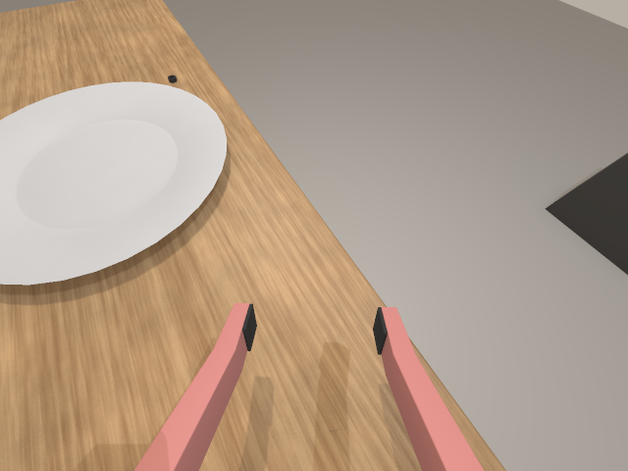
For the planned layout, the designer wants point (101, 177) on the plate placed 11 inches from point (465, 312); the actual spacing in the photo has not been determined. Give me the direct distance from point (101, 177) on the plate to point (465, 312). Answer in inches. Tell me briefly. Somewhere around 50.3 inches.
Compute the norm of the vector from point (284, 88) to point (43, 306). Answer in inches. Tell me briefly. 79.2 inches or so.
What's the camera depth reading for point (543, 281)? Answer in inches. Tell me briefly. Somewhere near 45.6 inches.
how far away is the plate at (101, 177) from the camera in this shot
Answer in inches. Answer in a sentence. The camera is 9.6 inches from the plate at (101, 177).
